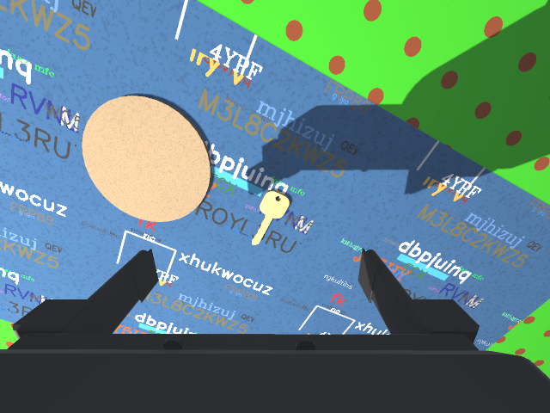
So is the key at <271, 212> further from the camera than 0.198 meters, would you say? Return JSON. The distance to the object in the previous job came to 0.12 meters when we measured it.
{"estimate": false}
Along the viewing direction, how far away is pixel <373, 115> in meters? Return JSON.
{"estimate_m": 0.144}
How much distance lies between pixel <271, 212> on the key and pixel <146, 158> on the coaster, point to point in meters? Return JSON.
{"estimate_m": 0.093}
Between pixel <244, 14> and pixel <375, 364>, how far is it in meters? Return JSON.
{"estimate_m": 0.166}
